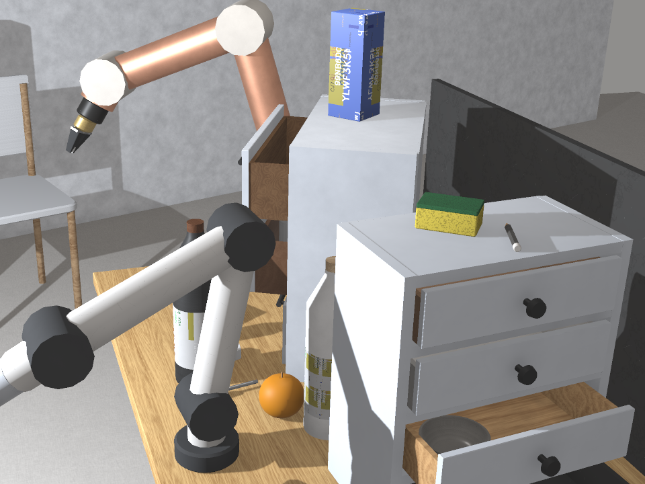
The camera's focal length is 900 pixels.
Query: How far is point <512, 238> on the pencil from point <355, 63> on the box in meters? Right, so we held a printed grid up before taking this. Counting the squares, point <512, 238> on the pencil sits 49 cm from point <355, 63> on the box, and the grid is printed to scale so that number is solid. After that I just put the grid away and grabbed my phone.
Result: 0.49m, as you mentioned.
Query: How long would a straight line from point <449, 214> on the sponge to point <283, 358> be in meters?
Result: Straight line: 0.5m.
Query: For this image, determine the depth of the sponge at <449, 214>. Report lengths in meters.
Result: 1.07m from the camera.
